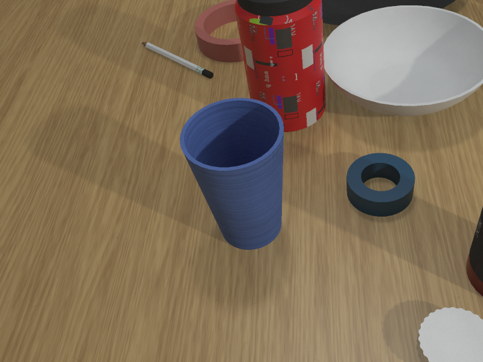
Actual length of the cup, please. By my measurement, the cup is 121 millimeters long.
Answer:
121 millimeters, as you mentioned.
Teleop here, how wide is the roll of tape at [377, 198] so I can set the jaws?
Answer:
54 millimeters wide.
